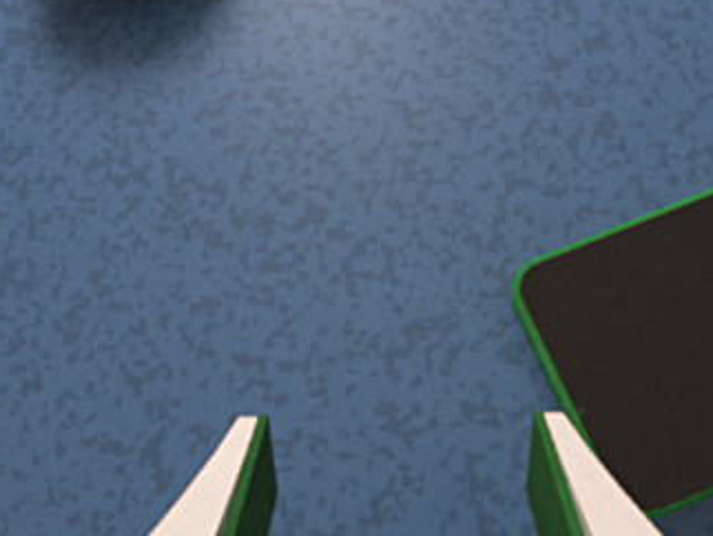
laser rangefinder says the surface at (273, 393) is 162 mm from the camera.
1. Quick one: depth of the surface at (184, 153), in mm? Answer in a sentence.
The surface at (184, 153) has a depth from the camera of 194 mm.
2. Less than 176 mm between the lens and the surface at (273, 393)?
Yes.
